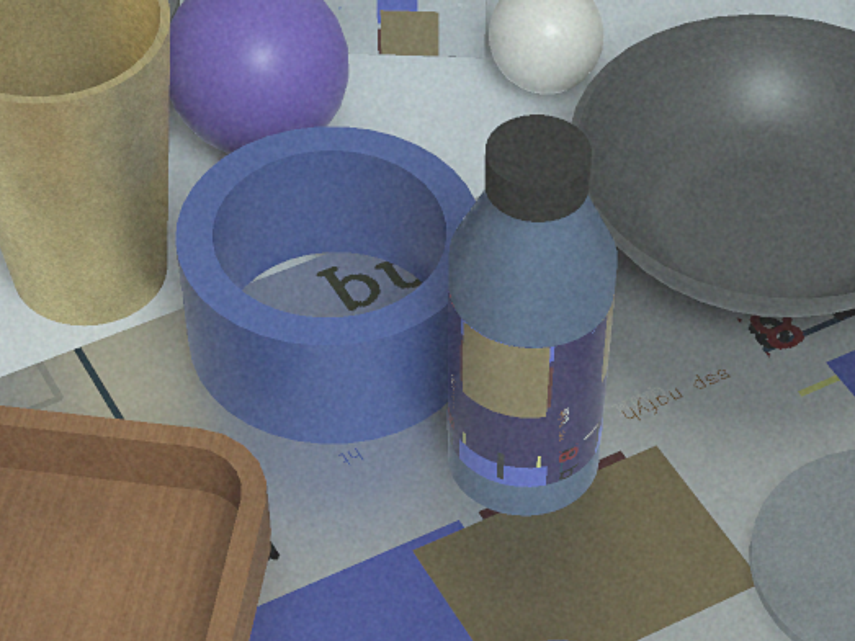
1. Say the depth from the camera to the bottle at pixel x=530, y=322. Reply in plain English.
It's roughly 0.652 metres from the lens.
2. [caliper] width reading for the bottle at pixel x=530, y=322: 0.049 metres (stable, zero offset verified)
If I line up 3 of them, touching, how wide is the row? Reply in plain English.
That comes to 0.147 metres.
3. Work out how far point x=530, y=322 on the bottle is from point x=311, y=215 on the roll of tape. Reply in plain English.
I get 0.155 metres.
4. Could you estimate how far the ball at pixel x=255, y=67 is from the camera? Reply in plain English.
Depth: 0.778 metres.
